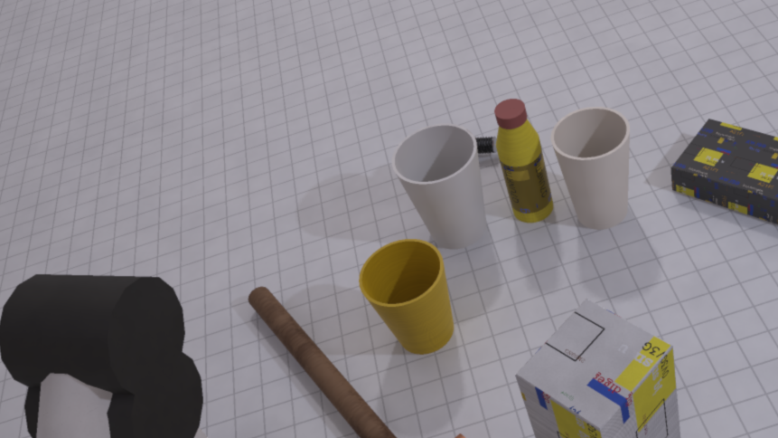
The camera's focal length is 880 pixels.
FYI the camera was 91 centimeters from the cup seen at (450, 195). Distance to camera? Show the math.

Distance from the camera = 91.0 cm (given)
So the depth is 91.0 cm.
